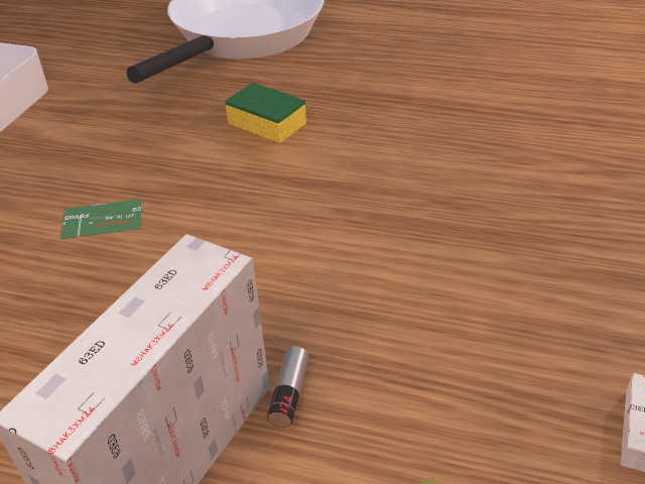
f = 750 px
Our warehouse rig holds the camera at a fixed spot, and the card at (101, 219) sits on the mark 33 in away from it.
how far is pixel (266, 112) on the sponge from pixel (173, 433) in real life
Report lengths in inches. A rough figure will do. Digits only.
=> 20
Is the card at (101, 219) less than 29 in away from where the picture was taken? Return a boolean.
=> False
